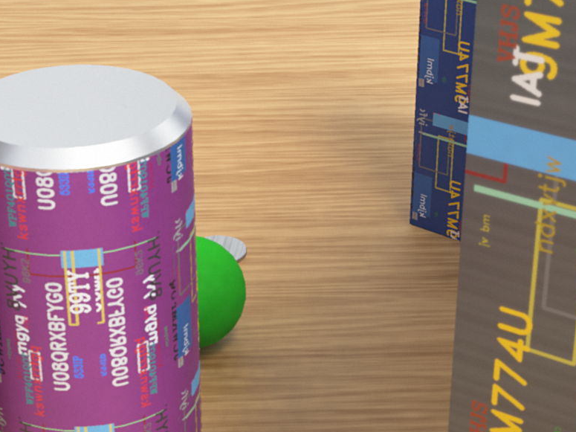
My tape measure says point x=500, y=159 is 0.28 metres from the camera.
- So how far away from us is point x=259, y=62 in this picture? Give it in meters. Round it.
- 0.71 metres
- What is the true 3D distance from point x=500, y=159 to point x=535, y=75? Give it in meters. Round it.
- 0.02 metres
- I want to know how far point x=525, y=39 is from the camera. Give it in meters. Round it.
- 0.27 metres
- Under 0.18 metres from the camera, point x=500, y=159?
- no
